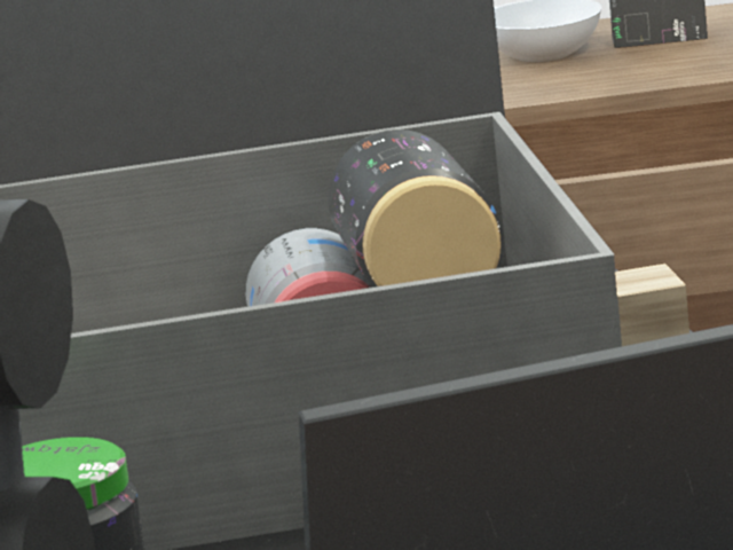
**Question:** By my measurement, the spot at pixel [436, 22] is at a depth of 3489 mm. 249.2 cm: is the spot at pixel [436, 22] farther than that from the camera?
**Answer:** Yes

